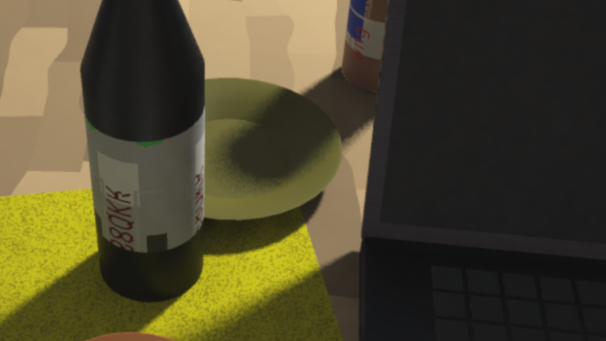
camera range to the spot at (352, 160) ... 61.1cm.
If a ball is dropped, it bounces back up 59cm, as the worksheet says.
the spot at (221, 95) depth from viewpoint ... 63.4cm.
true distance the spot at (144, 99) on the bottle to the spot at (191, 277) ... 13.3cm.
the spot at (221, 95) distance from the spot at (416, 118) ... 16.3cm.
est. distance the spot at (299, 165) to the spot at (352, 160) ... 3.9cm.
